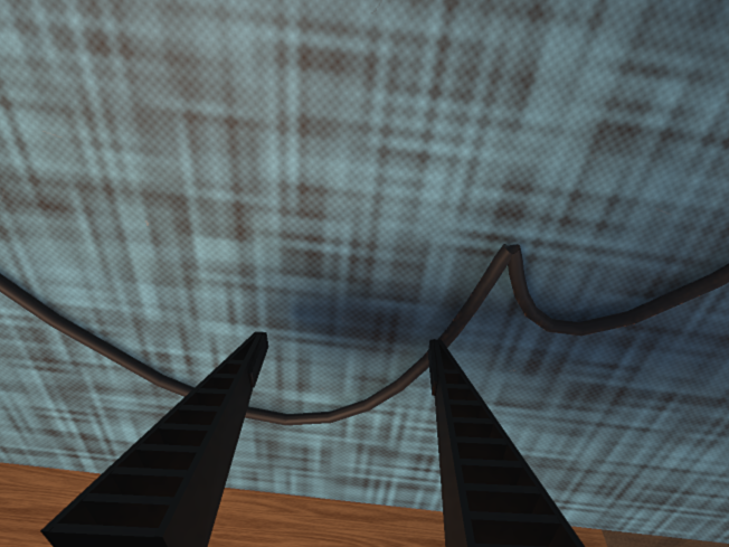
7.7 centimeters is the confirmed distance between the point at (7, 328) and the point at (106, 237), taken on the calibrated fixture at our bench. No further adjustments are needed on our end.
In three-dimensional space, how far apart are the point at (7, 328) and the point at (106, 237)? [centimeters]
It comes to 7.7 centimeters.
